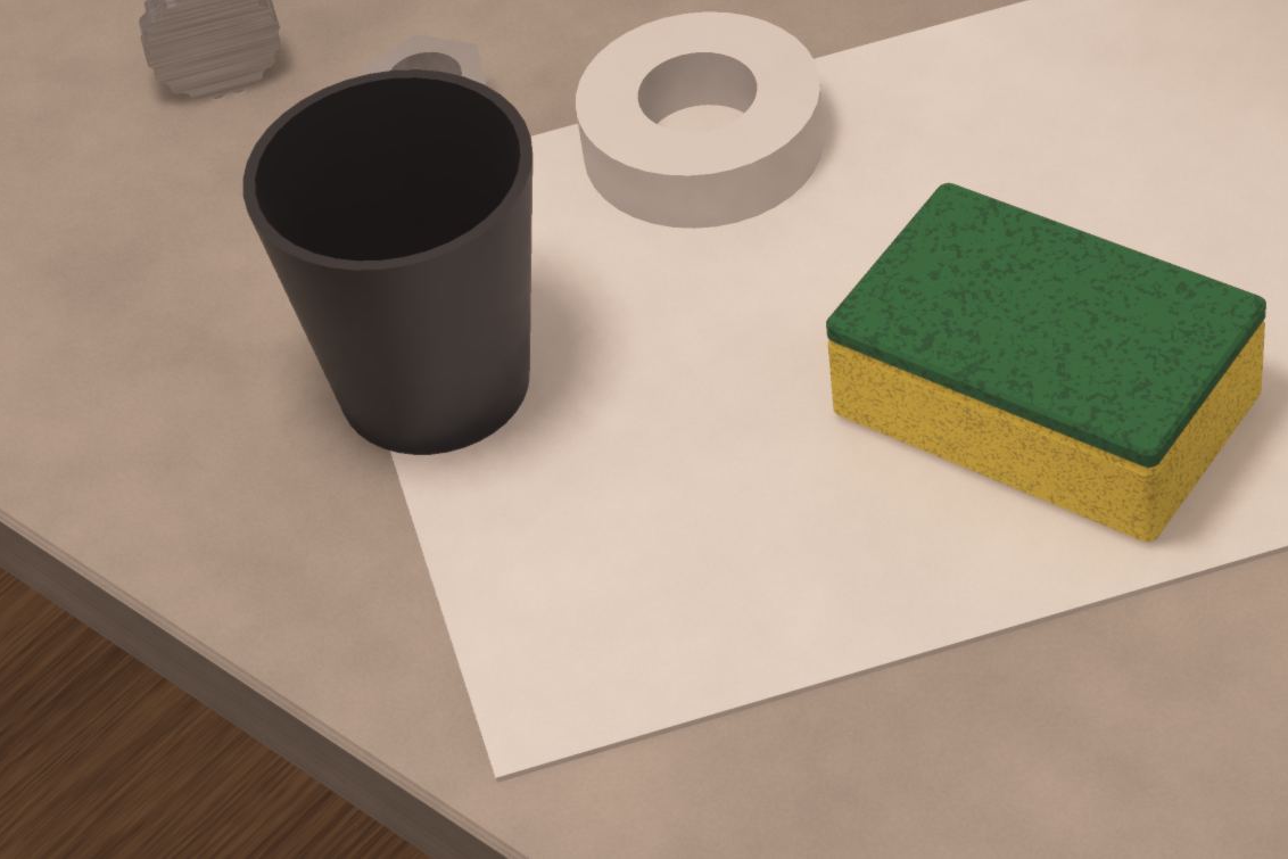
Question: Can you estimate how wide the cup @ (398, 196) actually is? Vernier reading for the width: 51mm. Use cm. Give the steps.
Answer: Actual span ≈ 5.1 cm (from the question)
Answer: 5.1 cm
